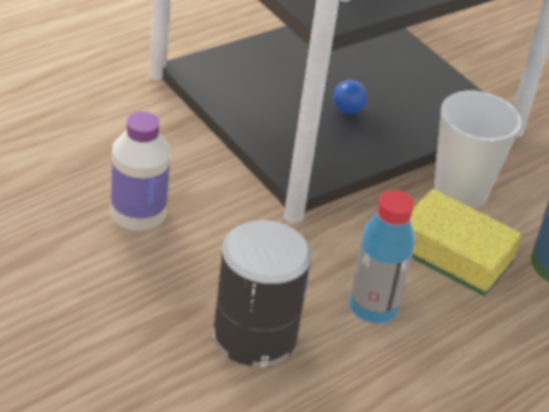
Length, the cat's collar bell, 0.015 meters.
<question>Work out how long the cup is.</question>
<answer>About 0.11 meters.</answer>
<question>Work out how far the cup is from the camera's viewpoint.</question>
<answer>About 1.24 meters.</answer>
